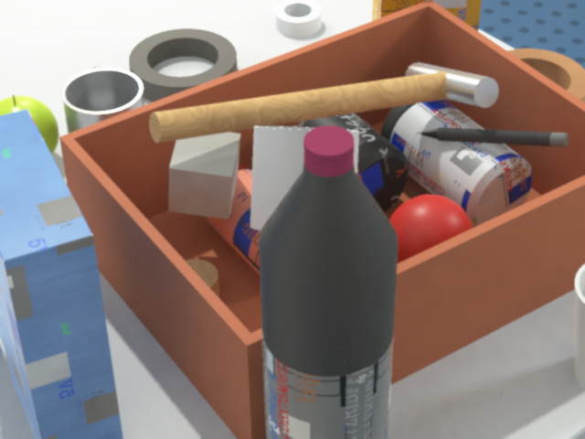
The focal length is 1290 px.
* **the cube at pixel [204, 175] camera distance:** 1.06 metres
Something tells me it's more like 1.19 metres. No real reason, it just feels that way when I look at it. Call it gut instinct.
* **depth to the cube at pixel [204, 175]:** 1.06 metres
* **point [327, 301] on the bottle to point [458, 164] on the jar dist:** 0.39 metres
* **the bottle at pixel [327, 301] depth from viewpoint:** 0.78 metres
